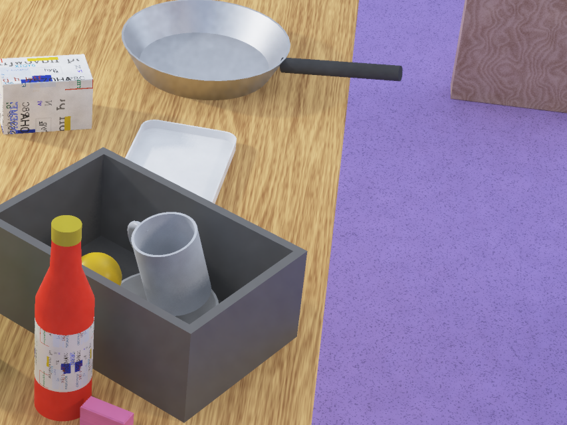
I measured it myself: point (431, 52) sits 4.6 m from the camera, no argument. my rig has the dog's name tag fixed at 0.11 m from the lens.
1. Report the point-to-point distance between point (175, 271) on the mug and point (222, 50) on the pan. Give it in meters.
0.78 m
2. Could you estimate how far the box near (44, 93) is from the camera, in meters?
2.5 m
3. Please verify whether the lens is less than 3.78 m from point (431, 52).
no
